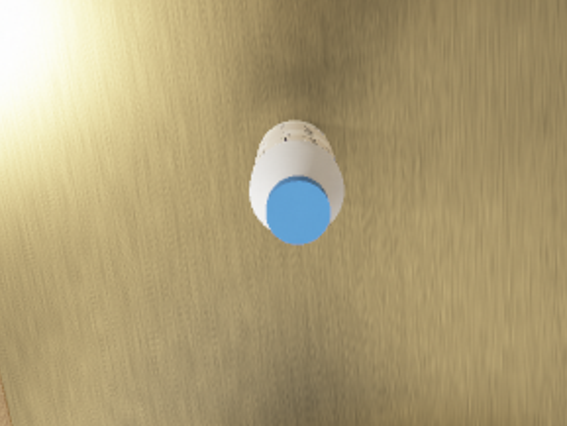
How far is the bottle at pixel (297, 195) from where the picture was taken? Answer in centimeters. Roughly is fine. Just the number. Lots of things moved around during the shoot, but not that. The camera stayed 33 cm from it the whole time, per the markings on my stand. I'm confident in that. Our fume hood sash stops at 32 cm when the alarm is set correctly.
33
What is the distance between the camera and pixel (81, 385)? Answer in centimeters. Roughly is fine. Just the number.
52
